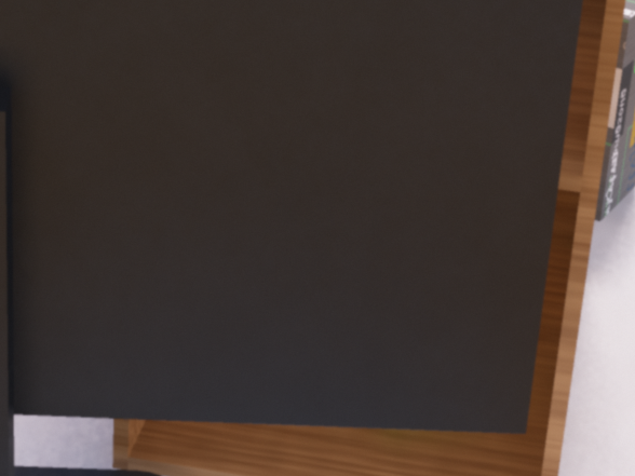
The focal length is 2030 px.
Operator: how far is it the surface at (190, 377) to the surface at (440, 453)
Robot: 8.6 inches
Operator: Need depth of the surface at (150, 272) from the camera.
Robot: 37.5 inches
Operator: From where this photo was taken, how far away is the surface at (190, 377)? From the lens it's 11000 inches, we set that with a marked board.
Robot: I think there's been a mix-up: it looks like 38.6 inches, not 11000 inches.
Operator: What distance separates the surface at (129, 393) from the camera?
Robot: 38.8 inches
